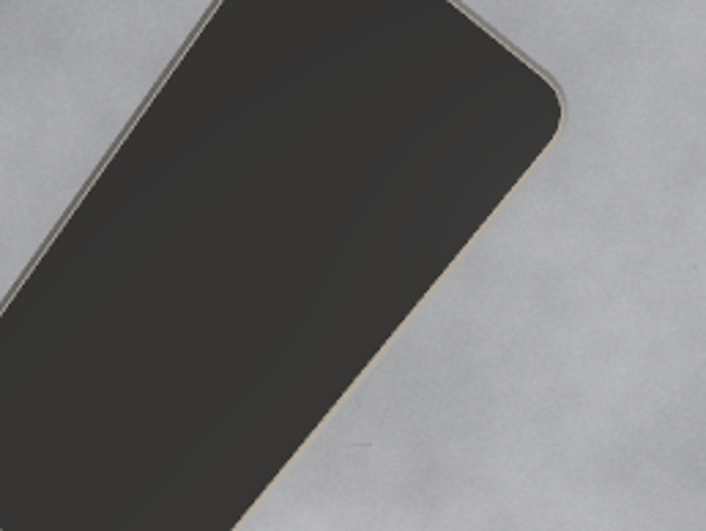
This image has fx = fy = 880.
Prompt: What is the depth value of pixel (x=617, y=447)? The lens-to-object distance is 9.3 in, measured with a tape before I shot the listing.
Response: 9.3 in

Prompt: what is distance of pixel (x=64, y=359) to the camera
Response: 8.3 in

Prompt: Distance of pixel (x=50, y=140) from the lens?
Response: 8.4 in

